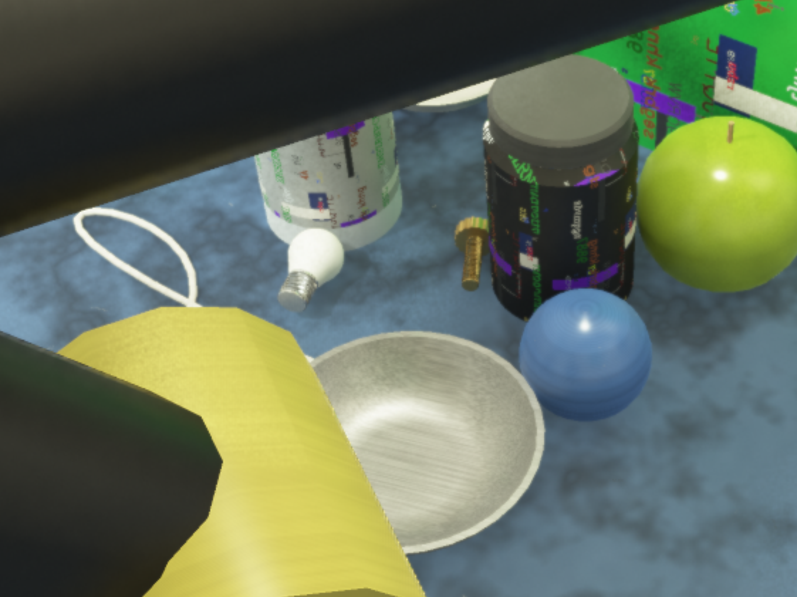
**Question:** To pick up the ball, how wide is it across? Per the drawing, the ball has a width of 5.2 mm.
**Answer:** That 5.2 mm doesn't fit this picture. I'd estimate 5.2 cm.

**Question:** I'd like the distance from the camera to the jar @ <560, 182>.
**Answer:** 60.2 cm

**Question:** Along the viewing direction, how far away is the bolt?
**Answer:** 68.6 cm

